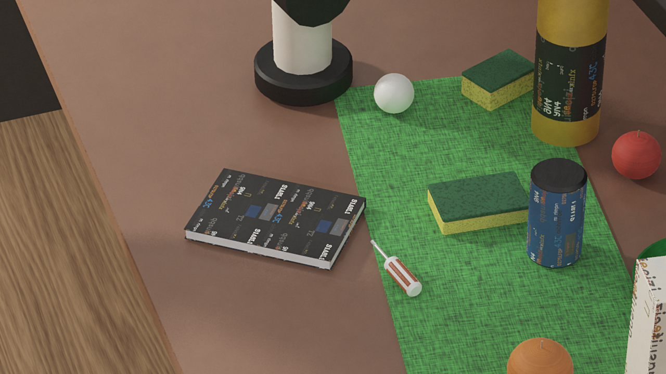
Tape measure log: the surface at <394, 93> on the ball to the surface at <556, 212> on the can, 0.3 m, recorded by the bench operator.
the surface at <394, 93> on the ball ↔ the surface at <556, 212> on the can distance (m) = 0.3
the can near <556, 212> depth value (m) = 1.88
